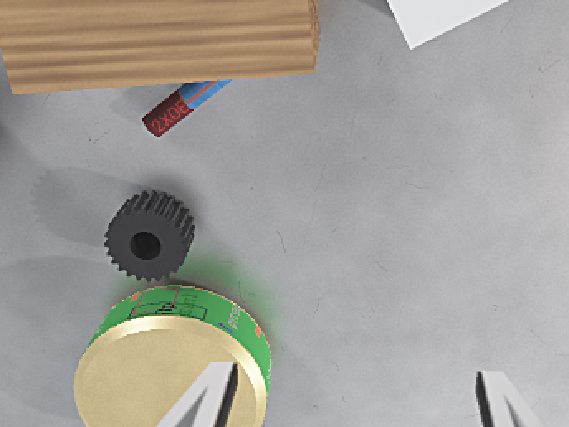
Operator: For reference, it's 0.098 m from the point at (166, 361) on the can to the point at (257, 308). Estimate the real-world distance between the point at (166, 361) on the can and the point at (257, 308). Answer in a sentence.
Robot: I get 0.098 m.
